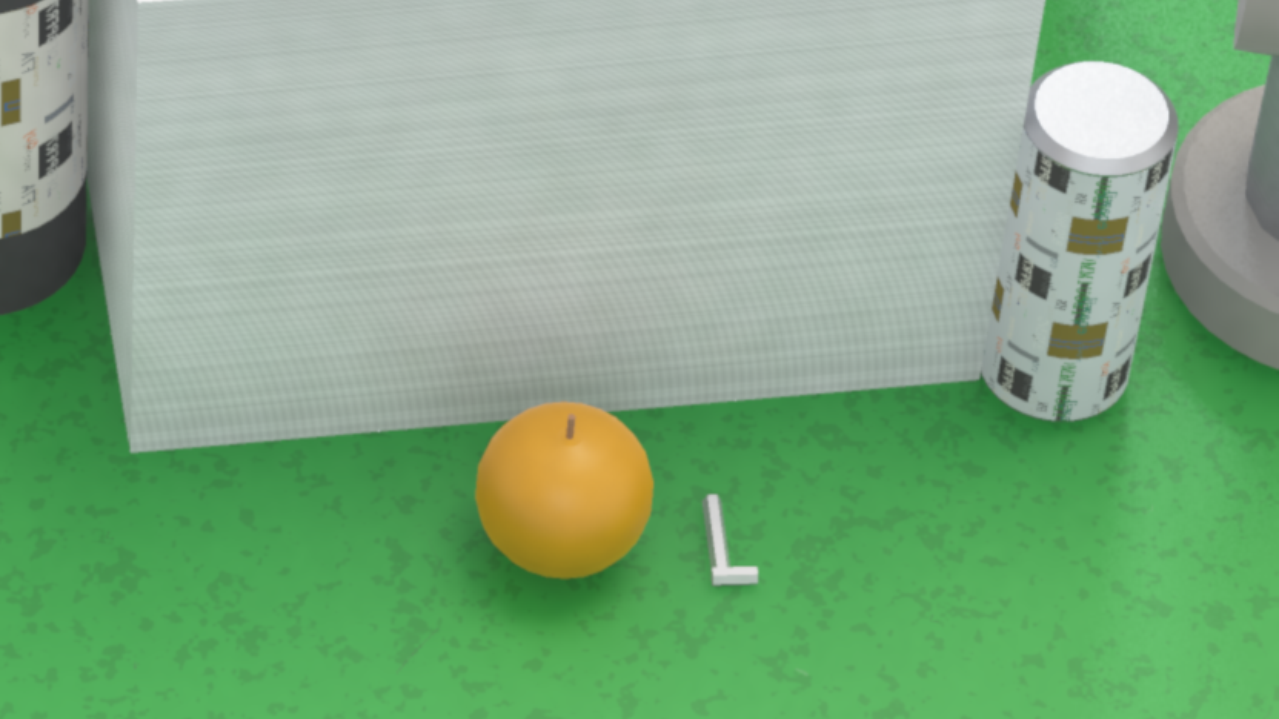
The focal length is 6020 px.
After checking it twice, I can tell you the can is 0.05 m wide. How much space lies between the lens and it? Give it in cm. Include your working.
Real size: about 5.0 cm (your figure)
Endpoints: (1006, 228), (1152, 255)
Size in pixels = sqrt((1152 - 1006)^2 + (255 - 228)^2) = 148 px
Distance from the camera = focal length * real size / size in pixels = 6020 * 5.0 / 148 = 203.4 cm
